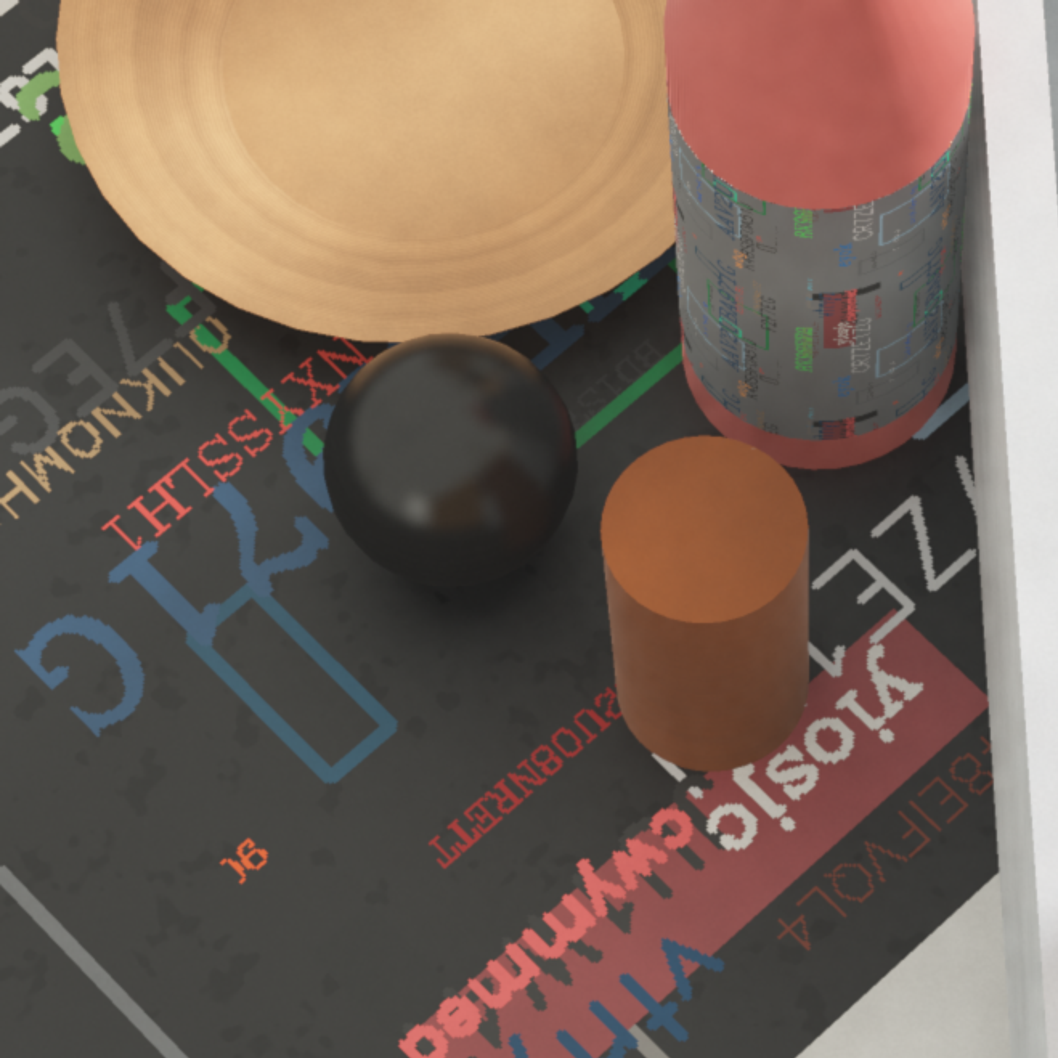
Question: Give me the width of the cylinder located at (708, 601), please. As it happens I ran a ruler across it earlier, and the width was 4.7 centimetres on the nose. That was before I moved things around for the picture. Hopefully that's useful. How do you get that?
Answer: Physical size = 4.7 cm, as given
So the width is 4.7 cm.
